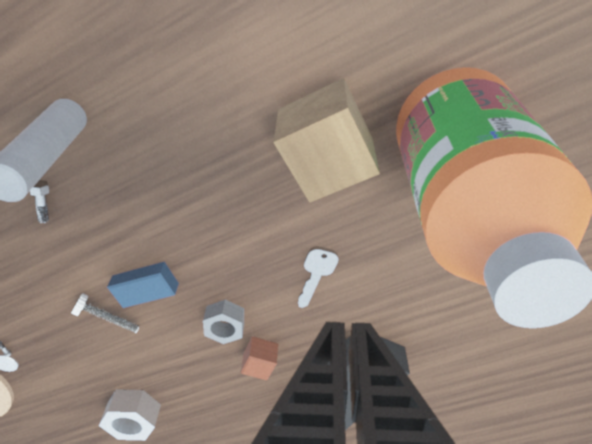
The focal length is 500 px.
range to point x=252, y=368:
35 cm
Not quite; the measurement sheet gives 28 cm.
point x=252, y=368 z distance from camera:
28 cm
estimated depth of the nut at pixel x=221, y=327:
28 cm
